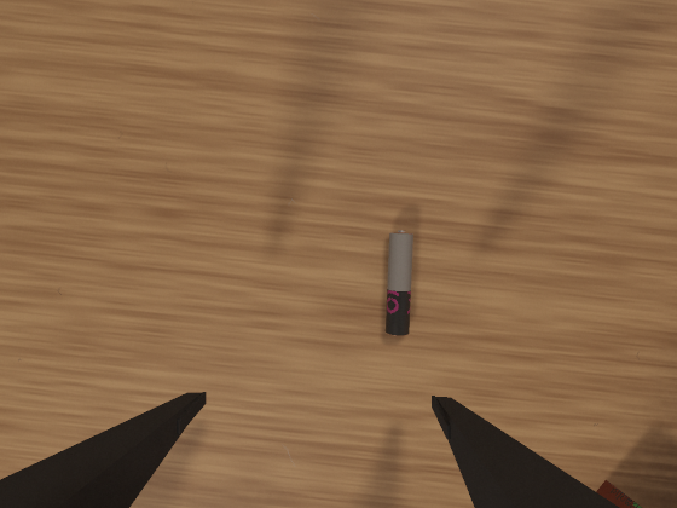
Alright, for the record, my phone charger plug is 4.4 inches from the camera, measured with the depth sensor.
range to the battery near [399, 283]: 6.5 inches.
